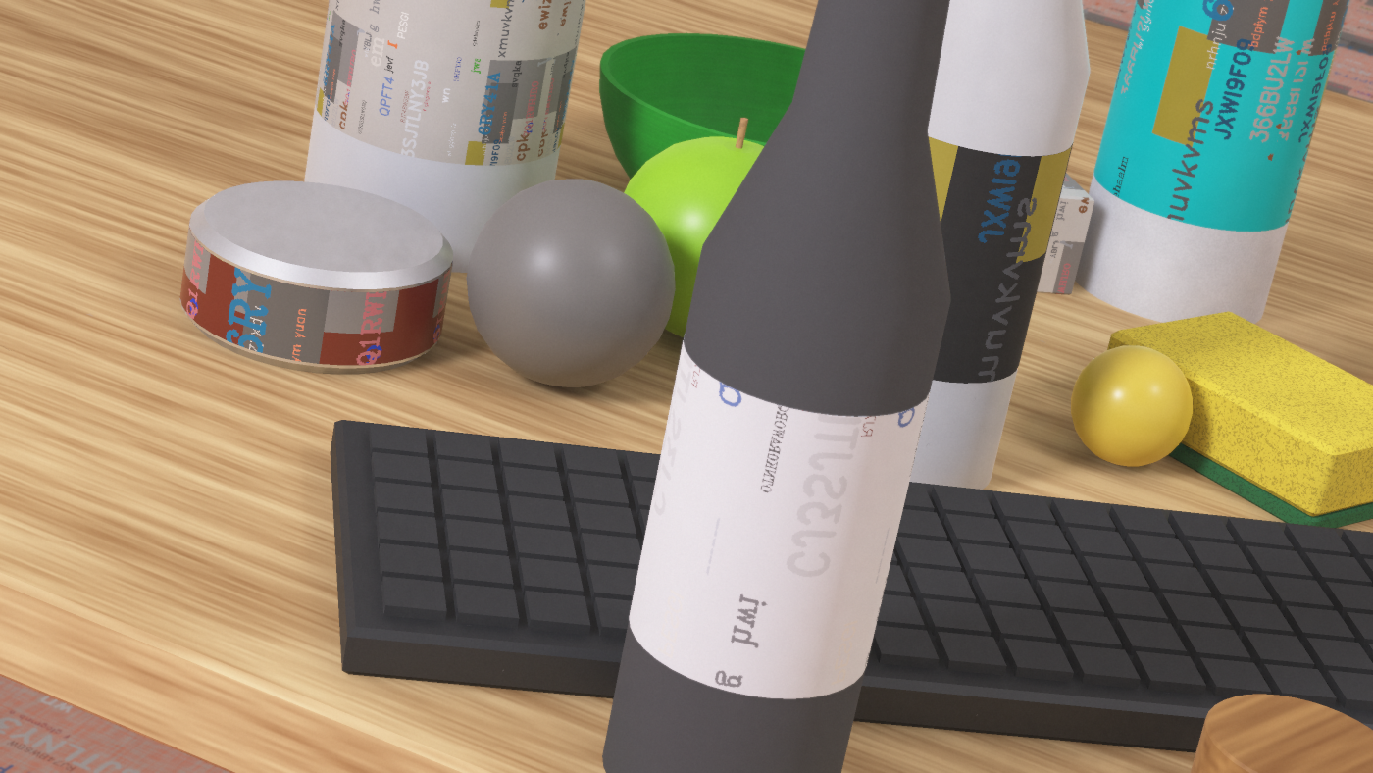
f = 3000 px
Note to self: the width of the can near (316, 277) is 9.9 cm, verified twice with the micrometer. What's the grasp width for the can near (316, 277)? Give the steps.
Real span ≈ 9.9 cm (given)
So the width is 9.9 cm.
